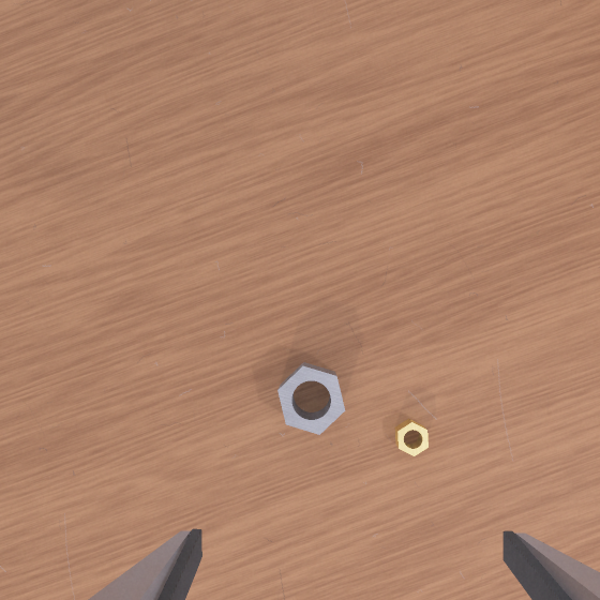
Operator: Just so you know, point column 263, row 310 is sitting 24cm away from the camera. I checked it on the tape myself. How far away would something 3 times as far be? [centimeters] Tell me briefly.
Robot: Going by the figure you gave, it's 72 cm.
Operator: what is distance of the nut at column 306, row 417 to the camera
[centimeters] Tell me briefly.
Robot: It's 22.6 cm away.
